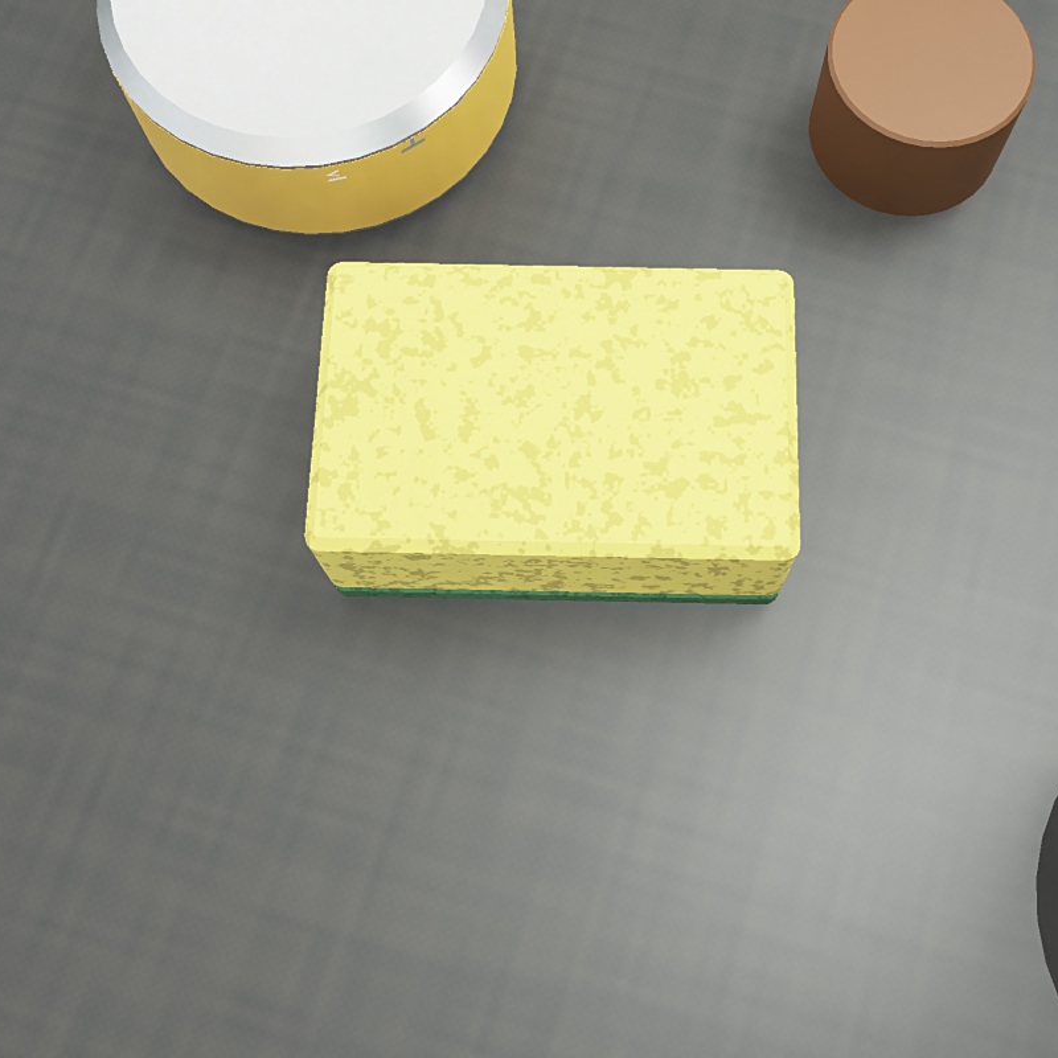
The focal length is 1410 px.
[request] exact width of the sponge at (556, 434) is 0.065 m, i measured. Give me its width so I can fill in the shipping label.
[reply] 0.065 m
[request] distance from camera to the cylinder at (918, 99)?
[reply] about 0.212 m
